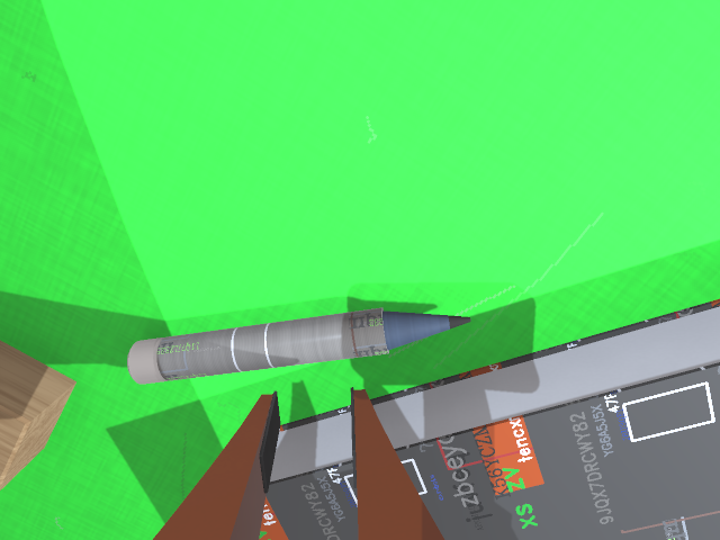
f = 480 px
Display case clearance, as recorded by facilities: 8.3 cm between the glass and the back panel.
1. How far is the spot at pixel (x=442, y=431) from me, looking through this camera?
11.5 cm
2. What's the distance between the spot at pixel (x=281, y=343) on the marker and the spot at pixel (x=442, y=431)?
4.4 cm
